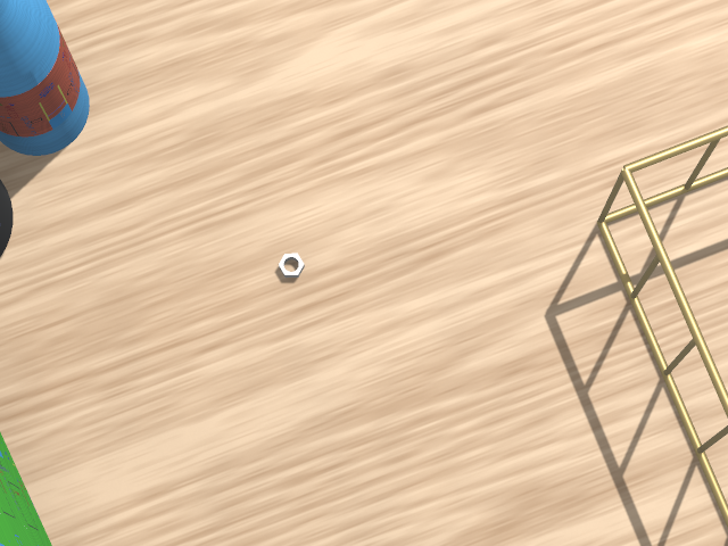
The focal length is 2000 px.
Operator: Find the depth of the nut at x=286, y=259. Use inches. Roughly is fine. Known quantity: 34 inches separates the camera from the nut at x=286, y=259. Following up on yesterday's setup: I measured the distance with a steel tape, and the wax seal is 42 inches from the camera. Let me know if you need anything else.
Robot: 34 inches
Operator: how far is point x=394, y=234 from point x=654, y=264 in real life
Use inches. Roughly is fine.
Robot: about 5 inches
